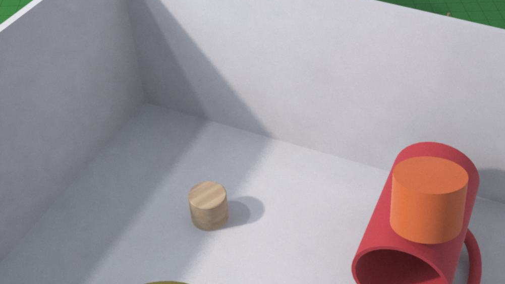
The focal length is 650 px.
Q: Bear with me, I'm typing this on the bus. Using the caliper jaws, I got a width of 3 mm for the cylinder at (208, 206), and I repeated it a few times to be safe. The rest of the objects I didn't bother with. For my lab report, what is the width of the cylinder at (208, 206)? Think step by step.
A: 3 mm can't be right, so I'll go by the picture.
Depth ≈ 53.3 cm
Edges: (189, 208), (227, 204)
Apparent size = √((227 − 189)² + (208 − 204)²) = 38 px
Physical size = depth × apparent size ÷ focal length = 53.3 × 38 ÷ 650 = 3.1 cm
